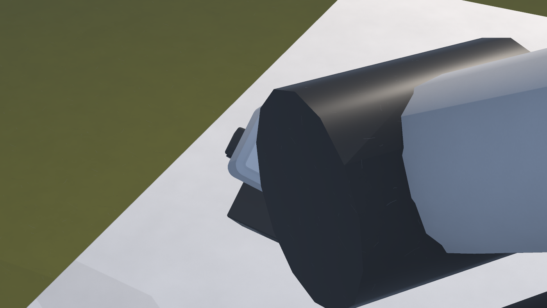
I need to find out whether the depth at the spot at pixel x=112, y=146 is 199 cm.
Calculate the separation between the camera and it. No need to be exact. 220 cm.
